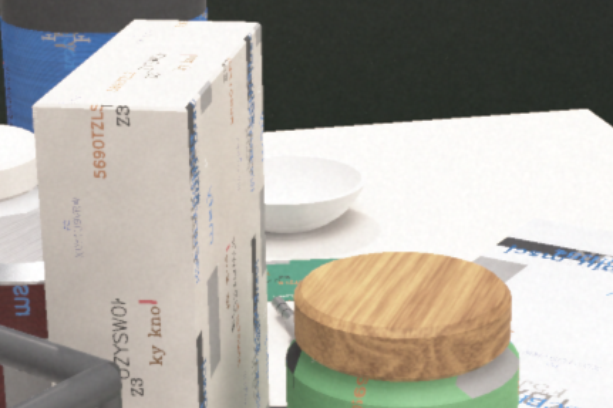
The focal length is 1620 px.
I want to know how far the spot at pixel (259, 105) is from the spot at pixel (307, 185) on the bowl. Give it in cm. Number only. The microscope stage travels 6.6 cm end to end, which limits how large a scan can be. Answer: 44.9
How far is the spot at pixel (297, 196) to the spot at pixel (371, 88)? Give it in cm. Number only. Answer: 243.7
